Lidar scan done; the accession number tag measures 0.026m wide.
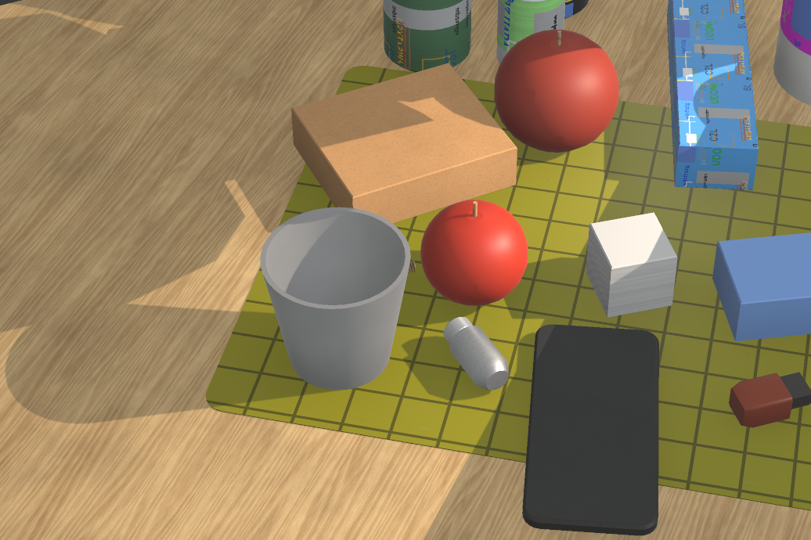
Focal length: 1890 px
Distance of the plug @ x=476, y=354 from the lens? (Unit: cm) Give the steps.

Real size ≈ 2.2 cm
Edge pixels: (461, 365), (491, 341)
Apparent size = √((491 - 461)² + (365 - 341)²) = 38 px
Depth = focal length · real size / apparent size = 1890 · 2.2 / 38 = 109.4 cm
